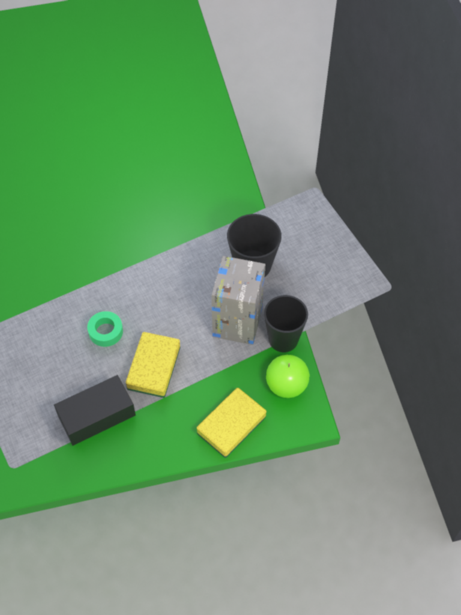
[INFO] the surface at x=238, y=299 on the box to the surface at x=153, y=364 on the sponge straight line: 0.18 meters
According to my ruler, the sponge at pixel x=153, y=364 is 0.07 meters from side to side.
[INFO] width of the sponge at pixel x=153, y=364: 0.07 meters
